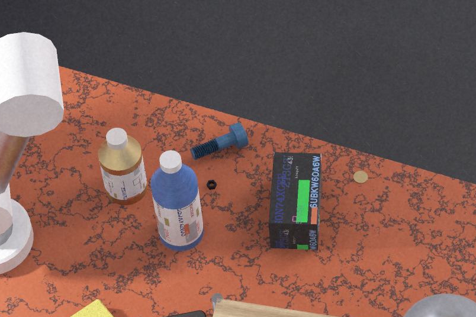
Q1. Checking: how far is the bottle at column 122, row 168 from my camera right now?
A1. 8.5 feet

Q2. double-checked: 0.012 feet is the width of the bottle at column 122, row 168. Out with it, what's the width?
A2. Roughly 0.2 feet. The 0.012 feet figure must have the wrong number or unit.

